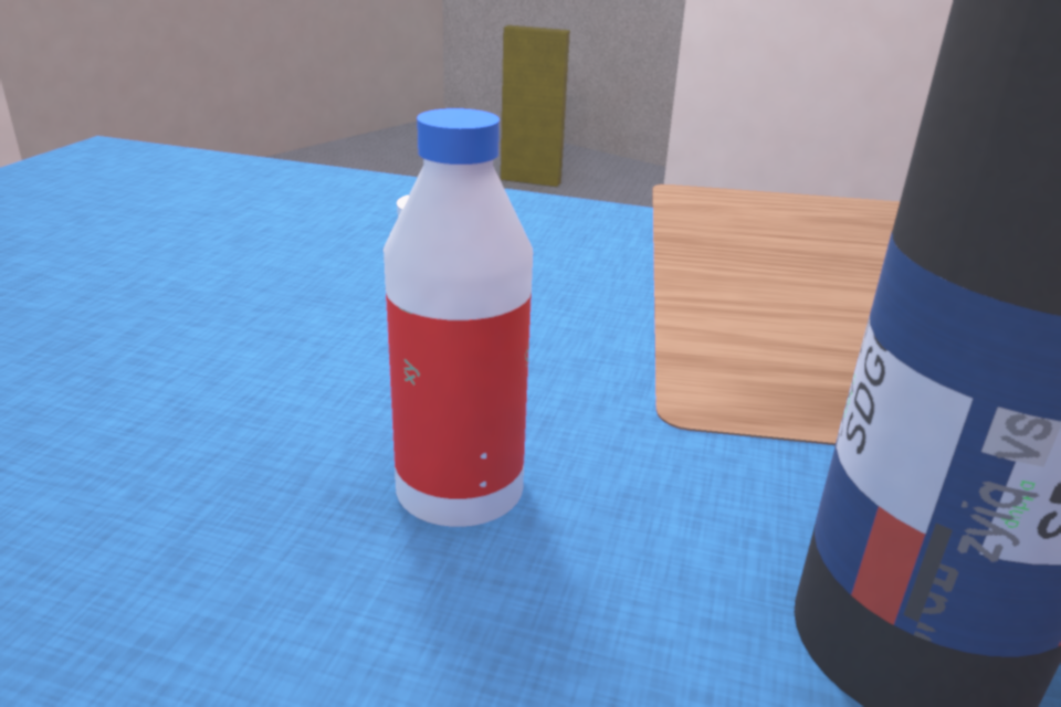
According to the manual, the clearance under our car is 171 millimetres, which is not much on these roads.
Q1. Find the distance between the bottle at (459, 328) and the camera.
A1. 314 millimetres

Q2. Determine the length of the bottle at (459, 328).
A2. 173 millimetres

